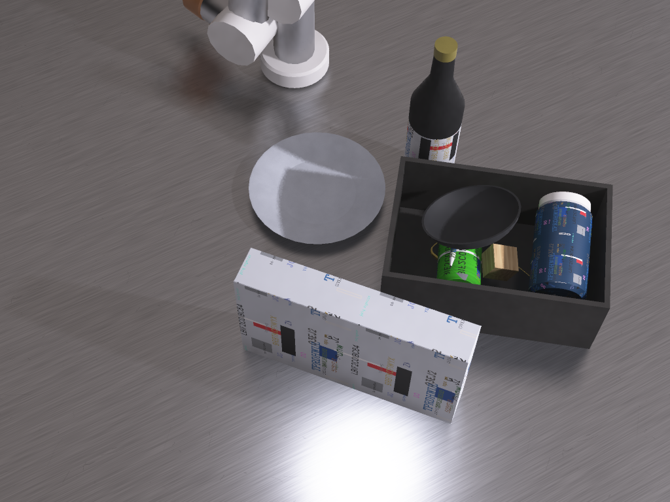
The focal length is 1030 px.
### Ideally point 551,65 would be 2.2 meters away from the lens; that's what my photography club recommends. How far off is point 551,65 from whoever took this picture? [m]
1.72

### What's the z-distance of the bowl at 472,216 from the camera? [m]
1.45

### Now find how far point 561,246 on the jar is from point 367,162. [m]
0.36

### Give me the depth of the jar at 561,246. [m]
1.37

